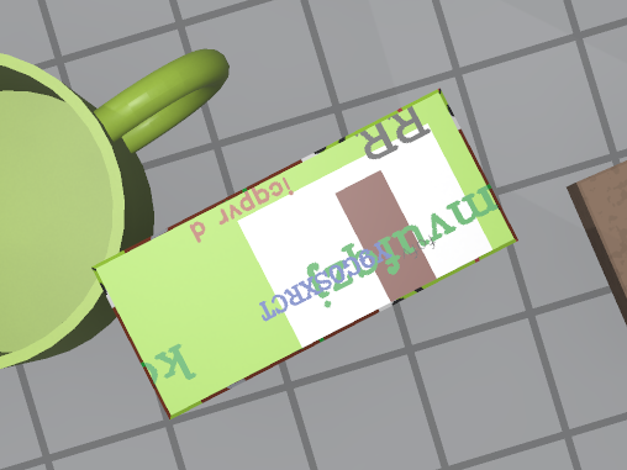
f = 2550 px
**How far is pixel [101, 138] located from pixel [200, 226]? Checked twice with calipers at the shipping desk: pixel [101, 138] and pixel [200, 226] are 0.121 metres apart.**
0.121 metres

